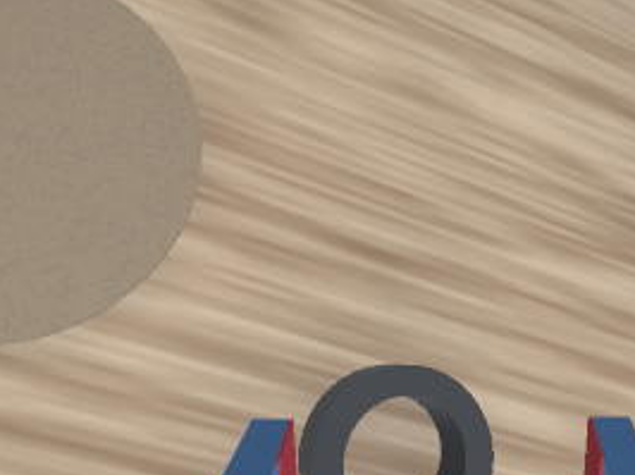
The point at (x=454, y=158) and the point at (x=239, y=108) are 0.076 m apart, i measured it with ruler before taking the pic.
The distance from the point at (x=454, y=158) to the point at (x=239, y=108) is 0.076 m.
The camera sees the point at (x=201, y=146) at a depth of 0.244 m.
